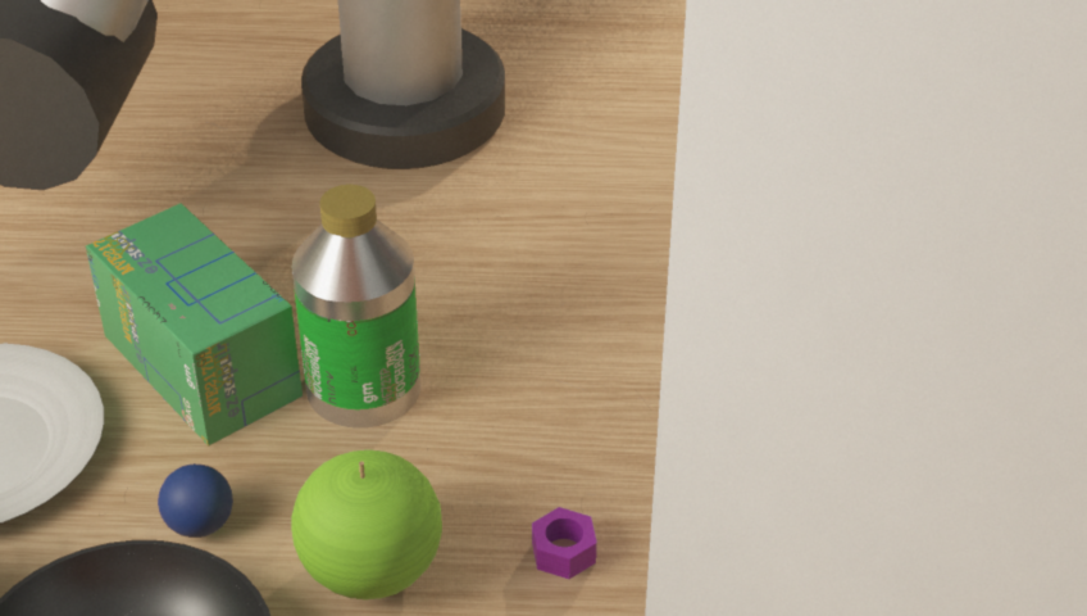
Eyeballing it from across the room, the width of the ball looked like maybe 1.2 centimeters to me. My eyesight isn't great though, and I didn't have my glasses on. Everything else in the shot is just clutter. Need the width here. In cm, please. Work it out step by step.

Depth ≈ 94.2 cm
Edge pixels: (158, 500), (232, 500)
Apparent size = 232 - 158 = 74 px
Focal length ≈ 1770 px
Actual size = depth × apparent size / focal length = 94.2 × 74 / 1770 = 3.9 cm
